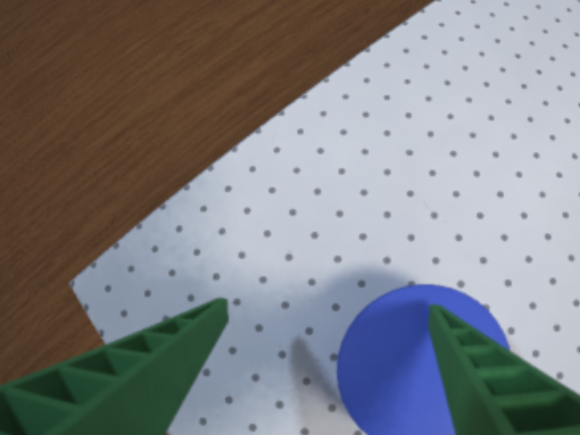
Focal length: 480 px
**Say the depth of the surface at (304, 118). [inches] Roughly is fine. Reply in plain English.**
I'd estimate 9 in.

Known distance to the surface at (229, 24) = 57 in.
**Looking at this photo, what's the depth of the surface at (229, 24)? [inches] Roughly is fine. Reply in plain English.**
It's 57 in away.

